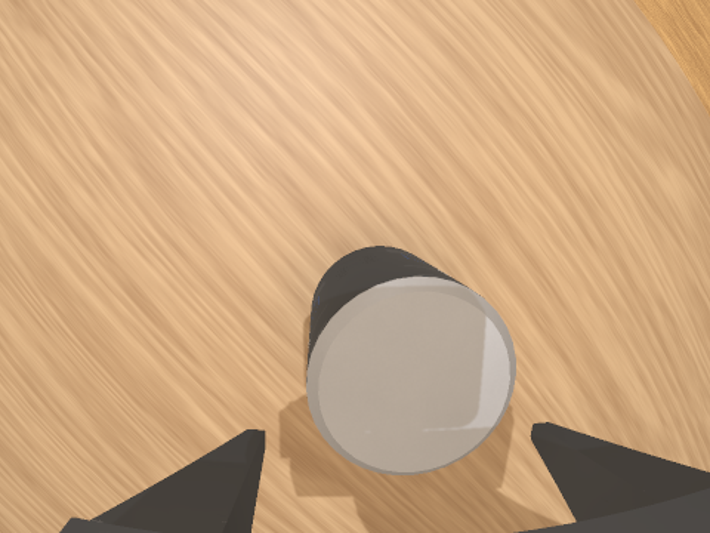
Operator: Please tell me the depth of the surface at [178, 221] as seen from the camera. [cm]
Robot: 24.6 cm
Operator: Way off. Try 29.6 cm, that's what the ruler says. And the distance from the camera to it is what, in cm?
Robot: 29.6 cm
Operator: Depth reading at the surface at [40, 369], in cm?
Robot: 30.2 cm
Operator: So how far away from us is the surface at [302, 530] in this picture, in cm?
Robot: 33.6 cm
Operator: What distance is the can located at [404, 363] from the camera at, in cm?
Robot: 18.2 cm
